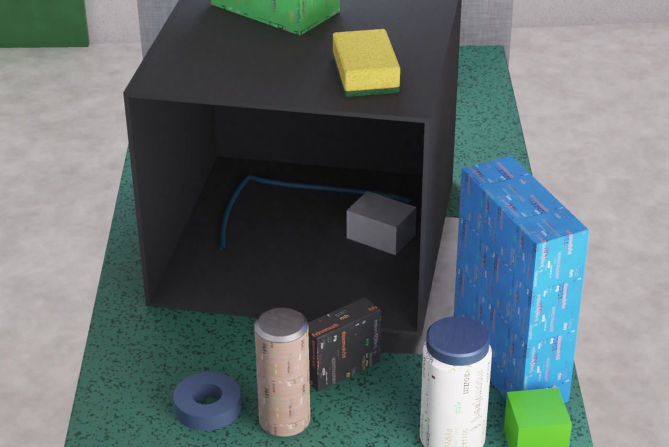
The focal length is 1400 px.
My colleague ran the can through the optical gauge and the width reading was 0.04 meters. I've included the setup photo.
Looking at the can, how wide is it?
Using the given value, 0.04 meters.

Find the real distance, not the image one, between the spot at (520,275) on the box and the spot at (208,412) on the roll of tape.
0.27 meters

